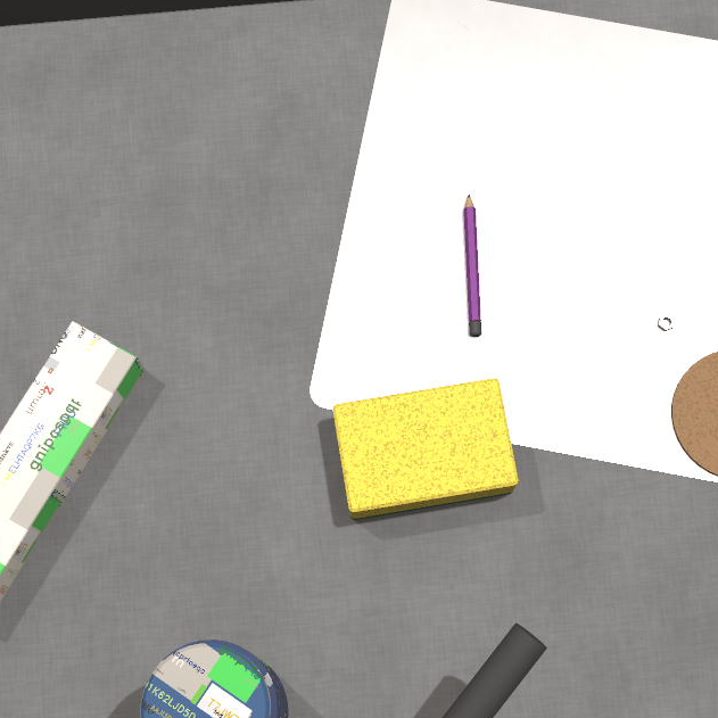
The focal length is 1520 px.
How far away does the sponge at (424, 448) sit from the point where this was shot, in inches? 38.1 inches
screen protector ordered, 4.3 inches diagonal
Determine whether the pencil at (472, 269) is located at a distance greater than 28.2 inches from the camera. Yep
